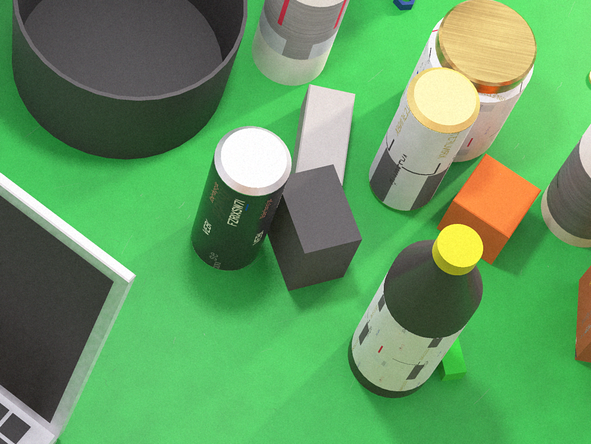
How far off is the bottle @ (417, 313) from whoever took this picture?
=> It's about 1.145 metres away.
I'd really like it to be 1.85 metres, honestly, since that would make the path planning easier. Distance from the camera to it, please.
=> 1.145 metres from the camera.
